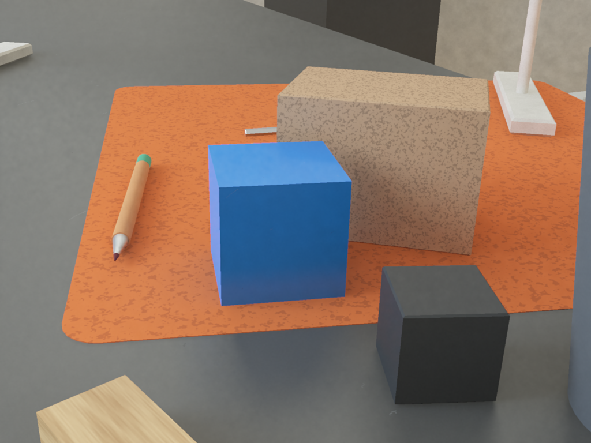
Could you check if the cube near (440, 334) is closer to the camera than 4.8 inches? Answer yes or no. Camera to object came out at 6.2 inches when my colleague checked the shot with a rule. no
